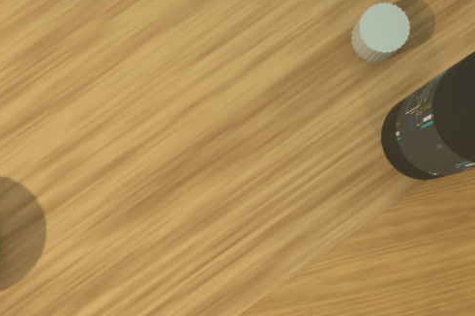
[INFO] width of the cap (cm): 3.8
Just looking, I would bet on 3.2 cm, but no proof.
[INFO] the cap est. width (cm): 3.8
